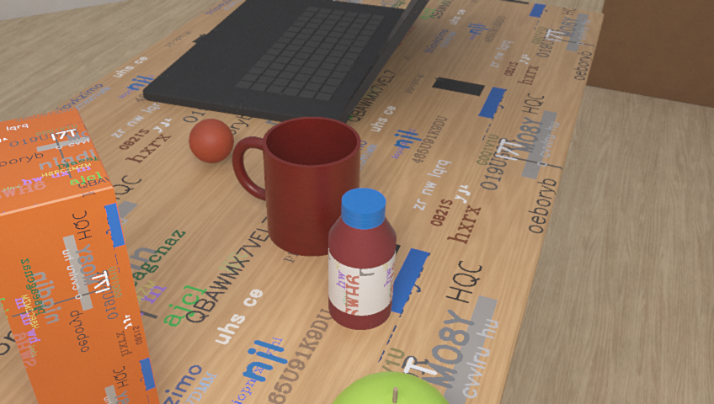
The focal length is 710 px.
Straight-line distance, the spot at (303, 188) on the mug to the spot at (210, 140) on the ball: 162 mm.
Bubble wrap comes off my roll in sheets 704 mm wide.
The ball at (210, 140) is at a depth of 668 mm.
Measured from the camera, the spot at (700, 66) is 2183 mm away.
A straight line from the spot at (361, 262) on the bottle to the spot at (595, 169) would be 1593 mm long.
